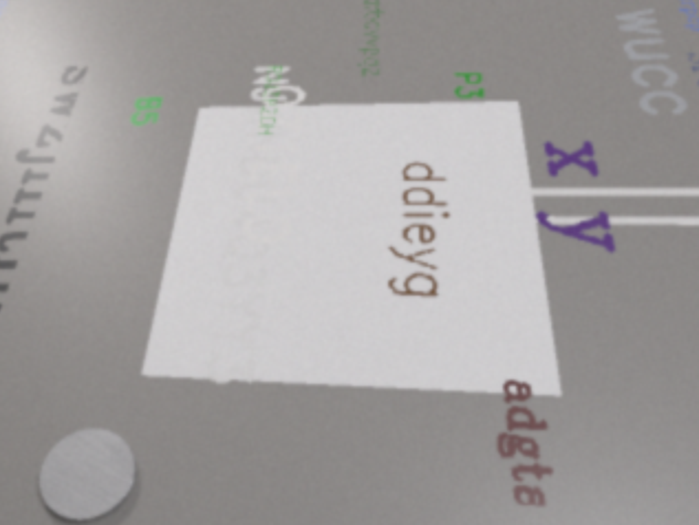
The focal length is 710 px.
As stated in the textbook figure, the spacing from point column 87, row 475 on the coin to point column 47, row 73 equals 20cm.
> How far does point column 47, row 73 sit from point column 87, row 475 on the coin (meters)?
0.2
